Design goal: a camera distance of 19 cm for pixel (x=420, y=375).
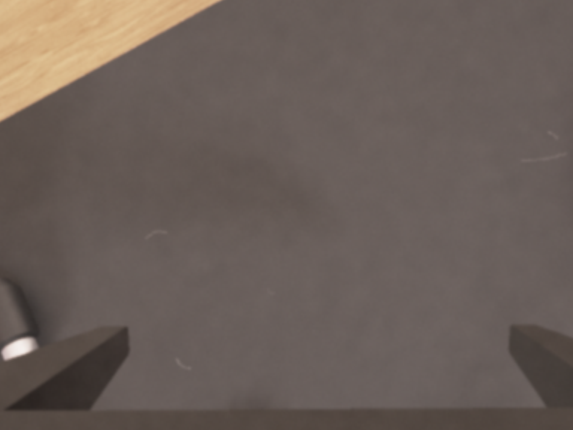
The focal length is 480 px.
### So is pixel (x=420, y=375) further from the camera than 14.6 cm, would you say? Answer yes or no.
Yes

